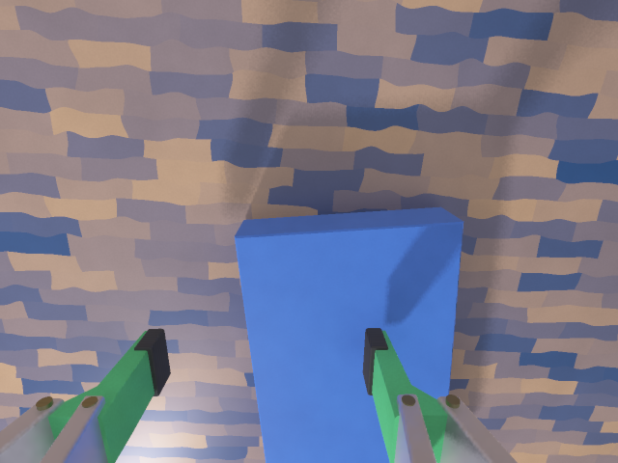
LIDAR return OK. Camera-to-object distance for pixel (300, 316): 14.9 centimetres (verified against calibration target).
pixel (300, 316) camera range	14.9 centimetres
